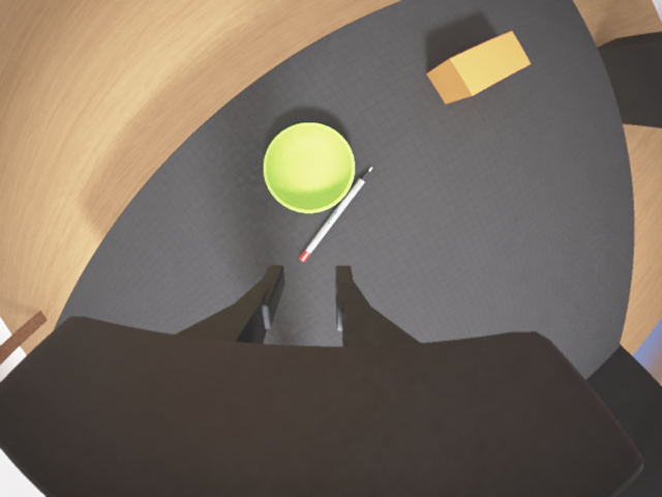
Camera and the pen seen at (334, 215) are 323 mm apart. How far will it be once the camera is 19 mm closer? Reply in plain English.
Going by the figure you gave, it's 304 mm.
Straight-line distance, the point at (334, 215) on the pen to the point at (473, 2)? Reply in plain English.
A string stretched from the point at (334, 215) on the pen to the point at (473, 2) would measure 376 mm.
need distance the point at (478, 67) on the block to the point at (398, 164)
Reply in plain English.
Going straight from the point at (478, 67) on the block to the point at (398, 164) covers 153 mm.
